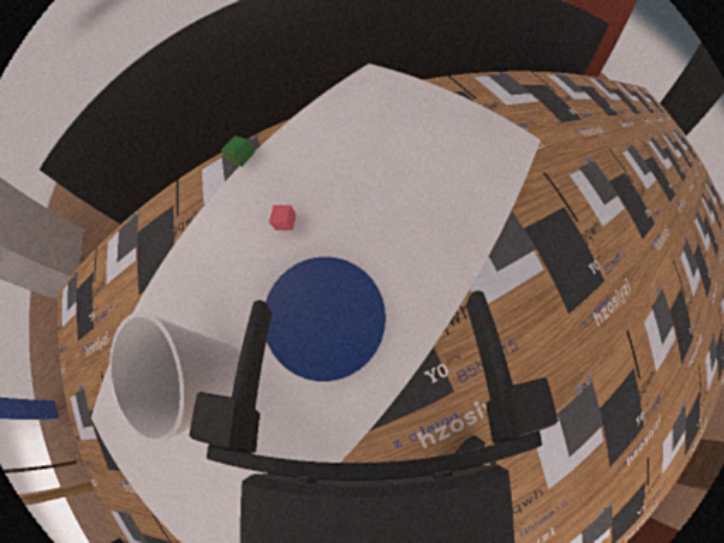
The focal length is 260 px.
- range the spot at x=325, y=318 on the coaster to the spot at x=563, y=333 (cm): 20.8
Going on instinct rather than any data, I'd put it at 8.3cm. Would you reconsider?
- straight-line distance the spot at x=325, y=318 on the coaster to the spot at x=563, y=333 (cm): 20.8
